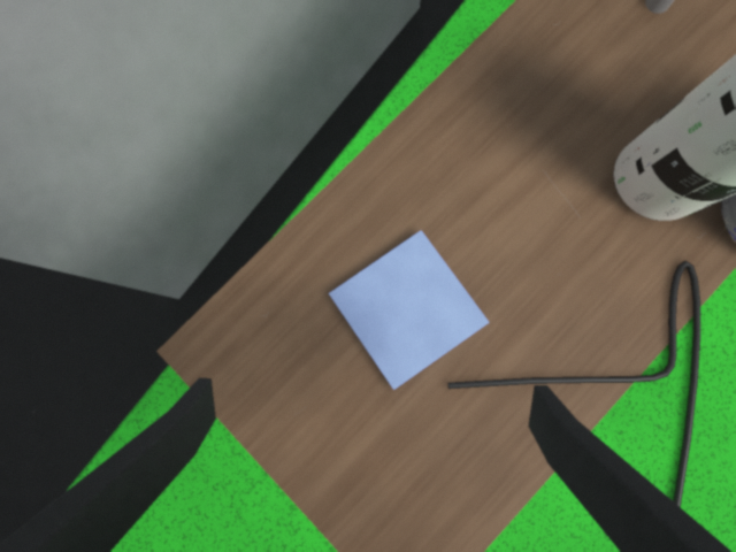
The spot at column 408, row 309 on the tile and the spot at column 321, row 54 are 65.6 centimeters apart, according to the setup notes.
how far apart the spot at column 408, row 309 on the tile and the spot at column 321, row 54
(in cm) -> 65.6 centimetres
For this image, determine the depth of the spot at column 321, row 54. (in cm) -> Depth: 73.3 centimetres.
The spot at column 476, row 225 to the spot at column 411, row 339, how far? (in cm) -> It comes to 6.9 centimetres.
